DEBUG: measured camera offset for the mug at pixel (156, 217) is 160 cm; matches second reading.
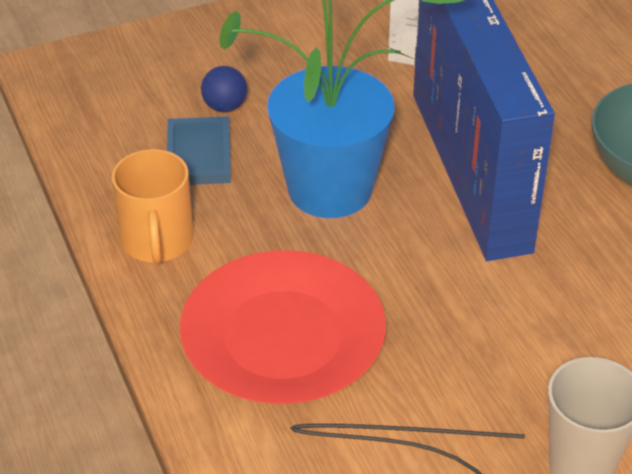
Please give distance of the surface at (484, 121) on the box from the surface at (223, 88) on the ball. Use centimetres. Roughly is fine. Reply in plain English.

Straight line: 39 cm.

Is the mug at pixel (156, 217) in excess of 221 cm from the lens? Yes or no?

no

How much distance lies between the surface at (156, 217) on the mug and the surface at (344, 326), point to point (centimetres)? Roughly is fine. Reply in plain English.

24 cm

